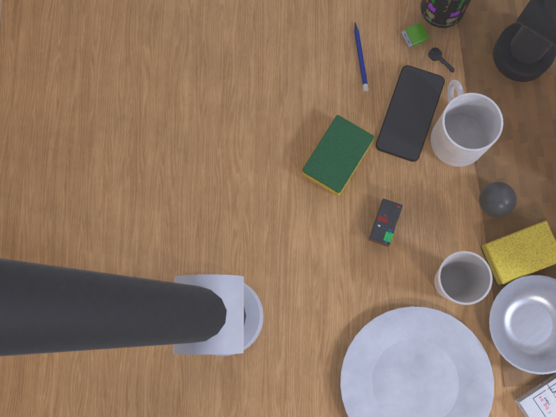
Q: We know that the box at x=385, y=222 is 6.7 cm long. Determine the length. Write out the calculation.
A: Actual span = 6.7 cm (your figure)
No estimate is needed, so the answer is 6.7 cm.
